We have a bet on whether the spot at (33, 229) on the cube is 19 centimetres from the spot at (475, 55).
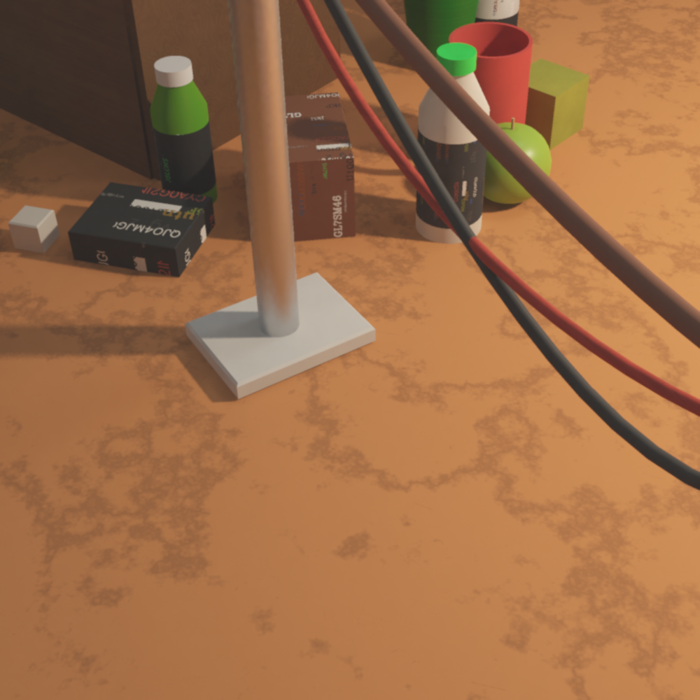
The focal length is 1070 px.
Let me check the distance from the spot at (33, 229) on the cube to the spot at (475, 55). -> ~38.1 centimetres
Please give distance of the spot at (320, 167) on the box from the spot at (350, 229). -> ~6.6 centimetres
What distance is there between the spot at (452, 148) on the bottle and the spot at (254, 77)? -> ~23.1 centimetres
